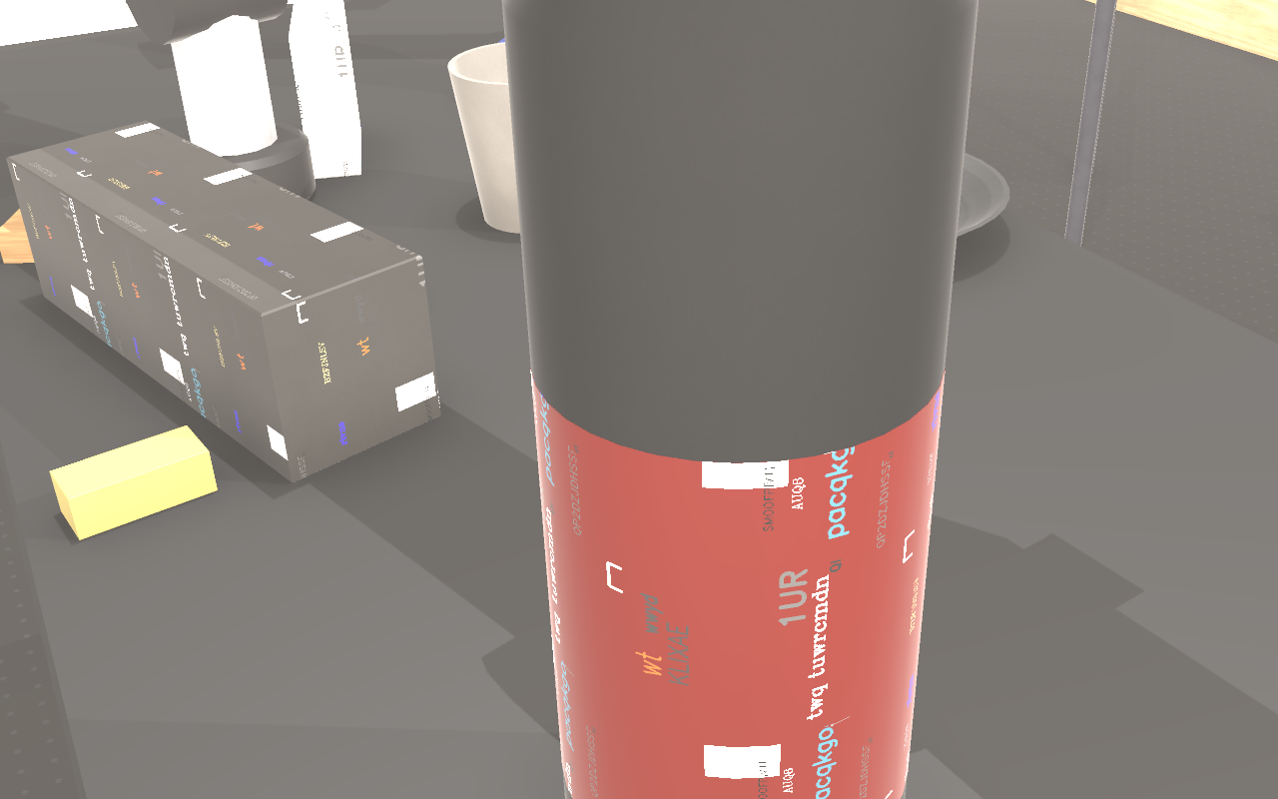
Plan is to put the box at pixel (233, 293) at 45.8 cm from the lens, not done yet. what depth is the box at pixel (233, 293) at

52.1 cm or so.

